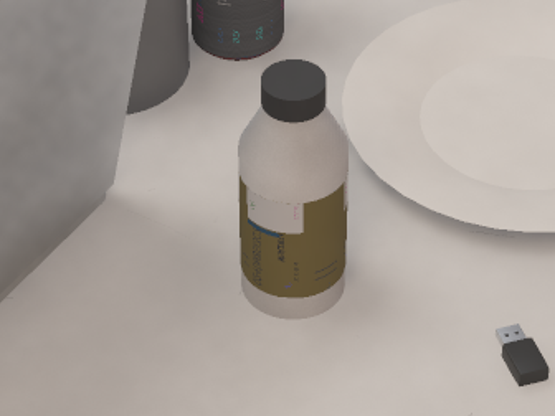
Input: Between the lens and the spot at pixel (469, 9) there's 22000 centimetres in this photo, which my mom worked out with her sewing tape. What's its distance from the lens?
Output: 22000 centimetres can't be right. It looks like about 111.9 centimetres.
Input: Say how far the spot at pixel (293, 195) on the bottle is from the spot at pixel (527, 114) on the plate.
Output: 21.3 centimetres
